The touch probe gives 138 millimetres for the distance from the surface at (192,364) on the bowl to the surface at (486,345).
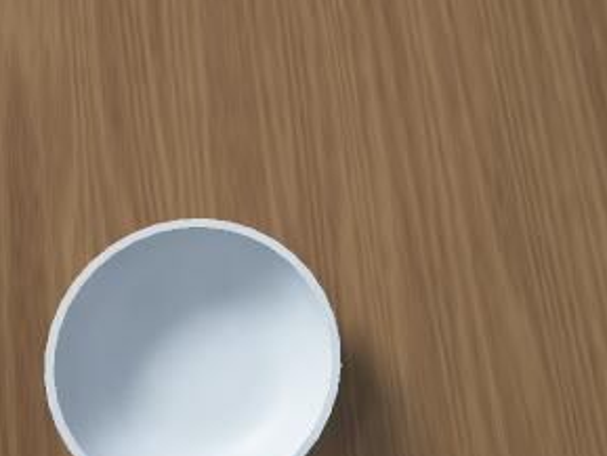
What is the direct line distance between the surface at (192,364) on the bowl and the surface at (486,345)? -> 138 millimetres.
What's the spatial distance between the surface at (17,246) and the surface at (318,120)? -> 158 millimetres.
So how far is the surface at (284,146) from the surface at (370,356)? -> 113 millimetres.
